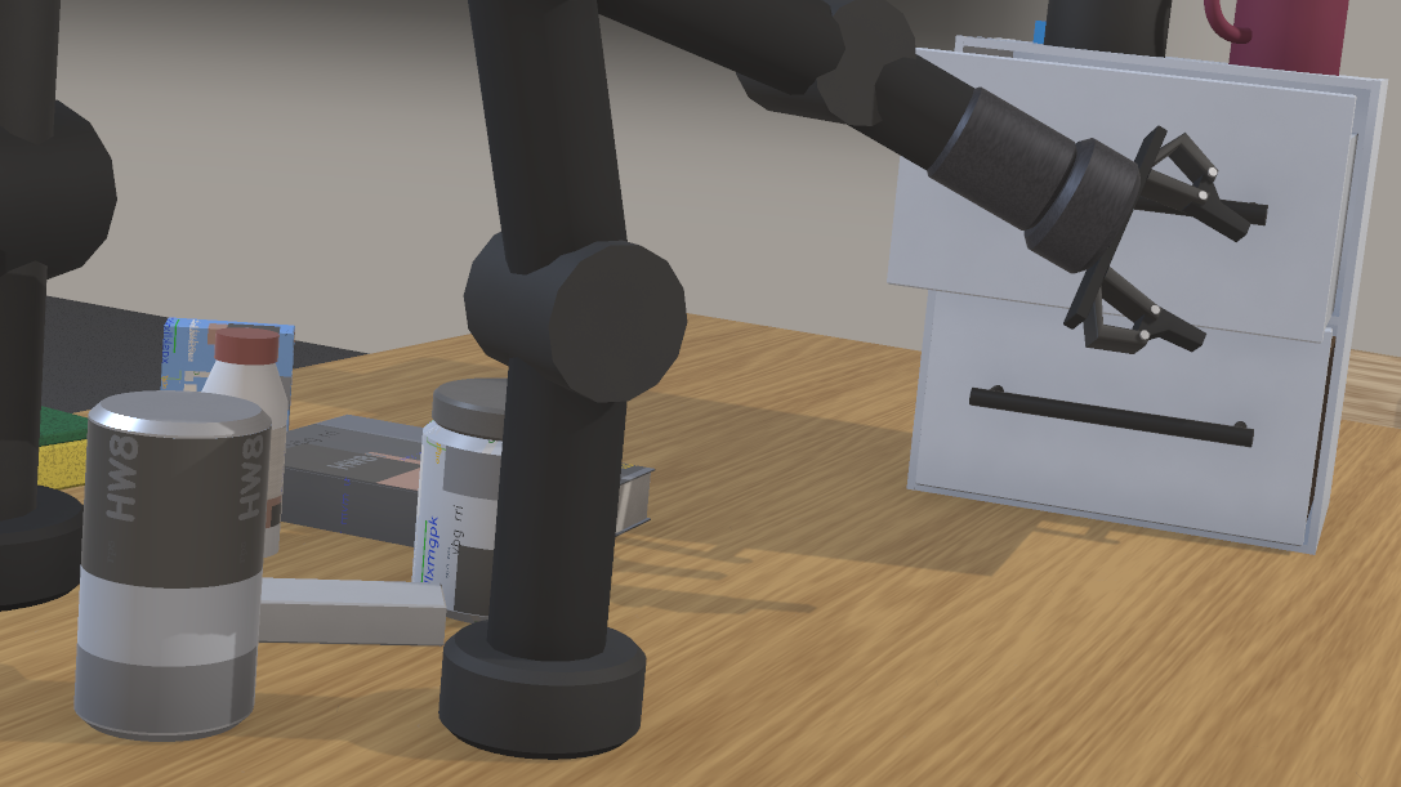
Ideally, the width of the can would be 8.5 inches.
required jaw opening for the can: 2.5 inches
